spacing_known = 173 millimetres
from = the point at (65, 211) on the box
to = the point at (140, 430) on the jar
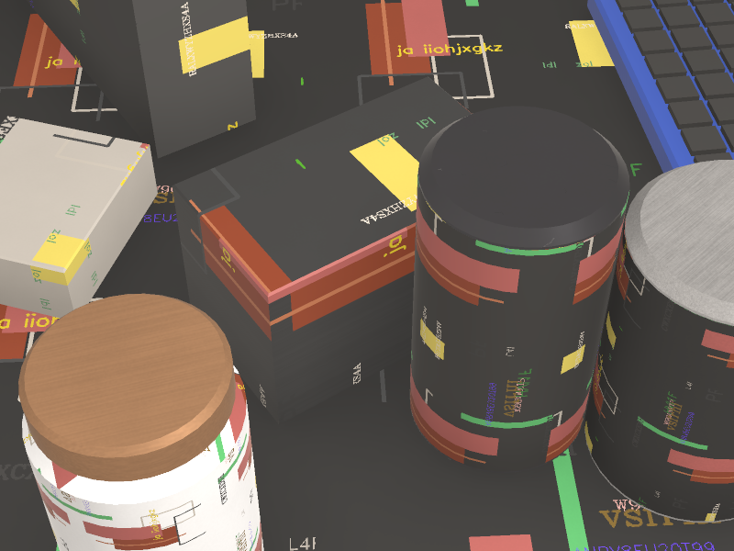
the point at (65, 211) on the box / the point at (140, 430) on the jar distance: 173 millimetres
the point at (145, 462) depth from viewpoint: 292 millimetres
